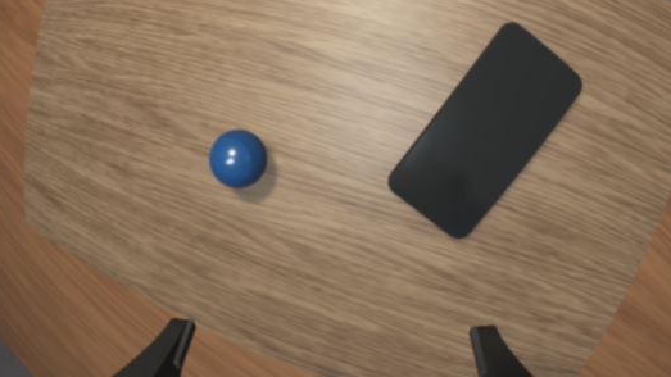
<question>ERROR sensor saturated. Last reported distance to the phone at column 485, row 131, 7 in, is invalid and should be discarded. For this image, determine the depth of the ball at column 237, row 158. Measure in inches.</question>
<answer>Approx. 10 in</answer>
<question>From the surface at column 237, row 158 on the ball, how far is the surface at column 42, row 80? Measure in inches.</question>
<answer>Approx. 11 in</answer>
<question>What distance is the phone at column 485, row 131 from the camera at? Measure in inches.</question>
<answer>Approx. 10 in</answer>
